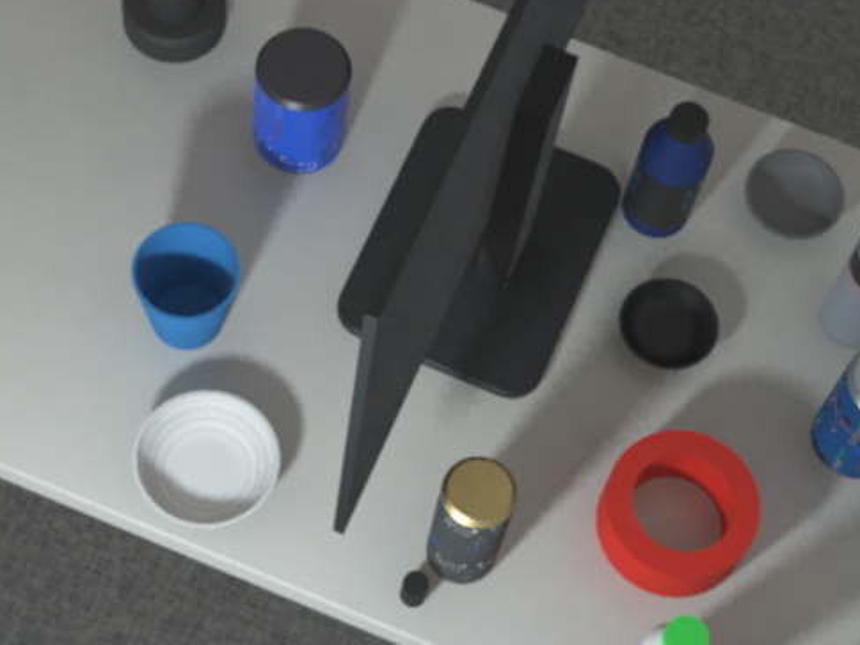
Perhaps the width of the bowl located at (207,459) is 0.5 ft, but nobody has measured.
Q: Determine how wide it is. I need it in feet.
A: 0.4 ft
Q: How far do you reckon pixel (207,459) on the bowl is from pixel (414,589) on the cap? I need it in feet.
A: 0.6 ft
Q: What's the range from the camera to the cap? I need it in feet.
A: 5.4 ft
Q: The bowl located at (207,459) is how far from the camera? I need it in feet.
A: 5.6 ft
